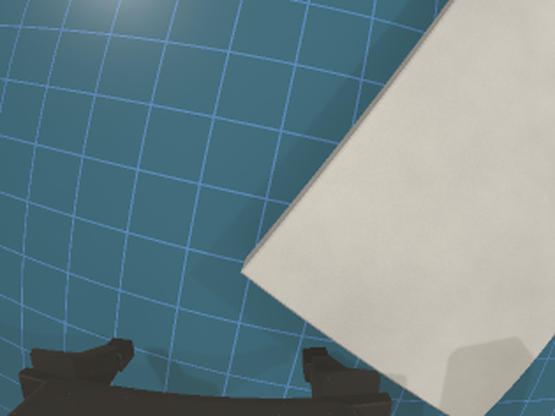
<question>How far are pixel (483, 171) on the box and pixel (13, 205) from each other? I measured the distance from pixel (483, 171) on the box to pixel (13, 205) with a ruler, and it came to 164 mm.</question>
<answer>164 mm.</answer>
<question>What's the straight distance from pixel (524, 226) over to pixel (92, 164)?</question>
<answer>144 mm.</answer>
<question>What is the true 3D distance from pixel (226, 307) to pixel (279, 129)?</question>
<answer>61 mm.</answer>
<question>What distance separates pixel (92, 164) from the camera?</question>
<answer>121 mm.</answer>
